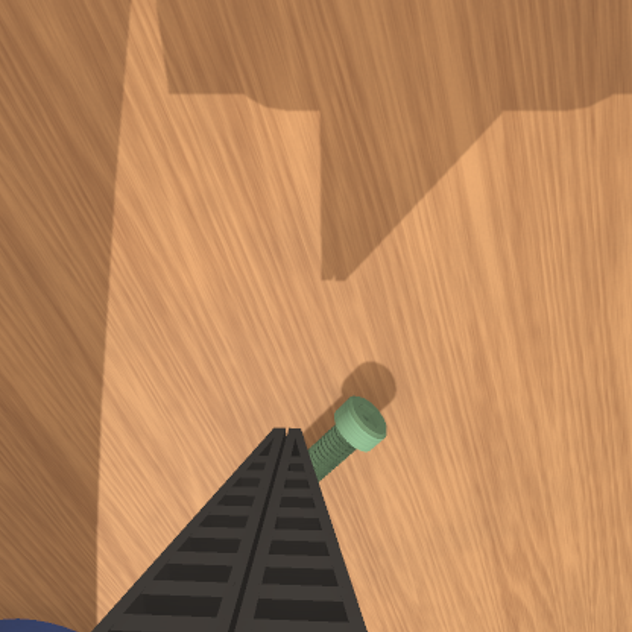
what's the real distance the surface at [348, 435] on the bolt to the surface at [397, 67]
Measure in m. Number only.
0.112

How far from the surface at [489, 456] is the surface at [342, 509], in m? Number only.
0.066

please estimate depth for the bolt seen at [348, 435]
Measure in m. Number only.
0.146

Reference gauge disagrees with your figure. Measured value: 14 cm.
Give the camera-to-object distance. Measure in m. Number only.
0.14

